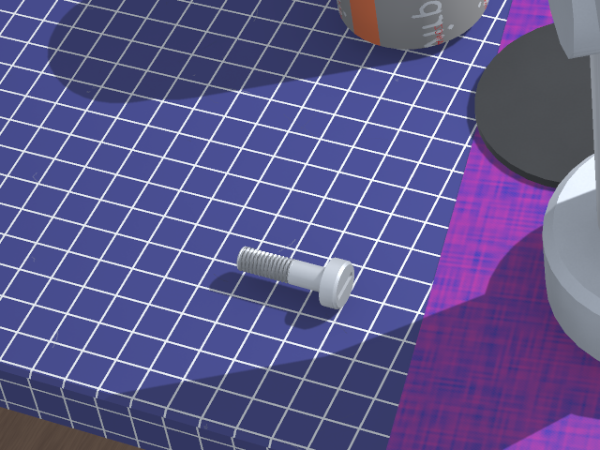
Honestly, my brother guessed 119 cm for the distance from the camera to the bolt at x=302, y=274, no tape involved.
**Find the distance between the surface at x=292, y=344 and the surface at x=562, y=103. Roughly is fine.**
Approximately 16 cm

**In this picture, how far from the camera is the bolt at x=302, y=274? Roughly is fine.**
Approximately 94 cm

